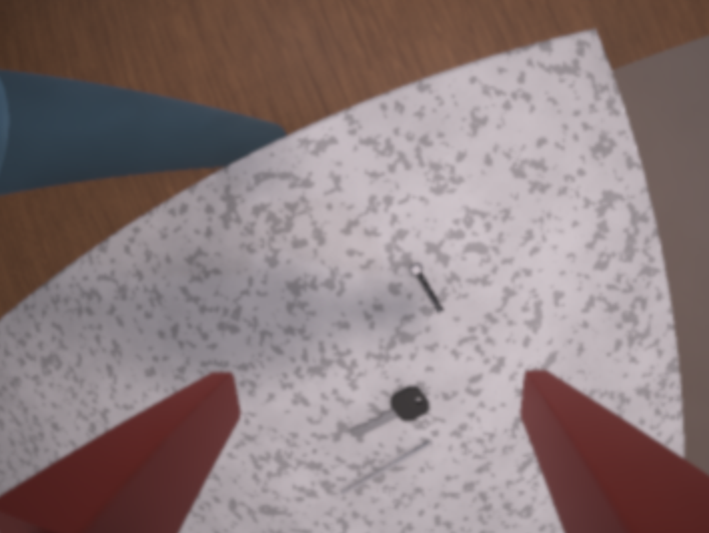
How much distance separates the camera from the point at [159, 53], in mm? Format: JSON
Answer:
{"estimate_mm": 865}
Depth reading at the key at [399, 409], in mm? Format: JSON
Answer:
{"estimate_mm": 236}
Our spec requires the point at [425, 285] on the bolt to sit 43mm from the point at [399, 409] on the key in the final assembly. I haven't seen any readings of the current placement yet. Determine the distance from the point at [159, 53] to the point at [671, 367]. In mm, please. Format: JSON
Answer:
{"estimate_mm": 1069}
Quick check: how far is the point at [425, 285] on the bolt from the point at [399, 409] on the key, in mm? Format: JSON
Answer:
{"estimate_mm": 74}
